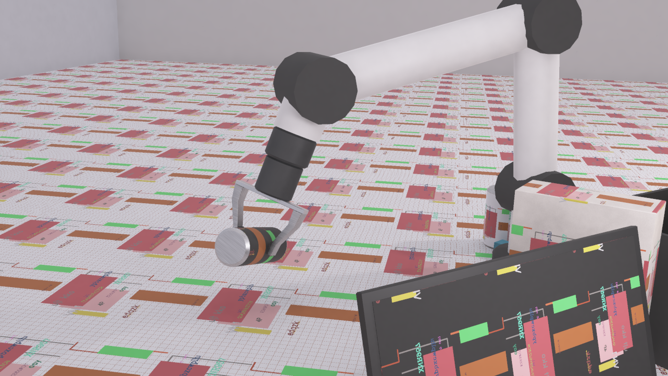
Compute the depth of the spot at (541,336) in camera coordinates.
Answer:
Approximately 66.5 cm.
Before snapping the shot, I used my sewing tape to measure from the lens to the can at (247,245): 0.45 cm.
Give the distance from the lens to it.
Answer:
0.45 cm can't be right. It looks like about 95.5 cm.
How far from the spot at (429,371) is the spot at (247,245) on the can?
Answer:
Approximately 41.8 cm.
